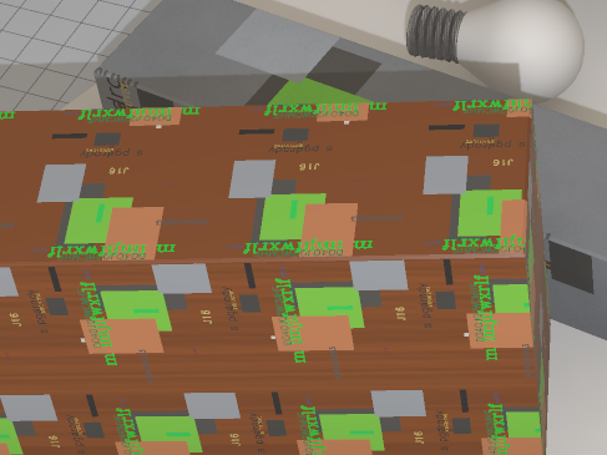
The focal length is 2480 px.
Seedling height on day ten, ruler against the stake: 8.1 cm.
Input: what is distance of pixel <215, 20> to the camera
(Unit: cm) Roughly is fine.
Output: Around 77 cm.
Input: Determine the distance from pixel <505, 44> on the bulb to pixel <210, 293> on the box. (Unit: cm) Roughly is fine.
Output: Close to 17 cm.
